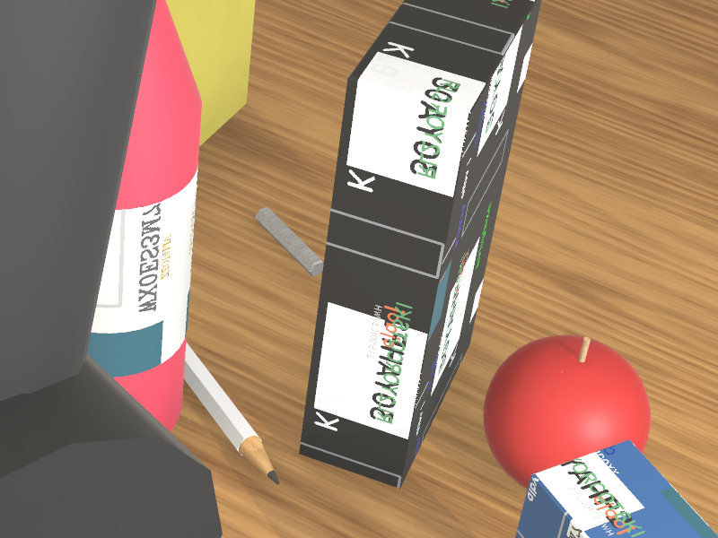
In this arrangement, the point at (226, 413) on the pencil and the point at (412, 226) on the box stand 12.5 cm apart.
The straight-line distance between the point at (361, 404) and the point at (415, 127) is 12.3 cm.
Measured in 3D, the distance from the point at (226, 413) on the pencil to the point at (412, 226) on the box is 12.5 cm.
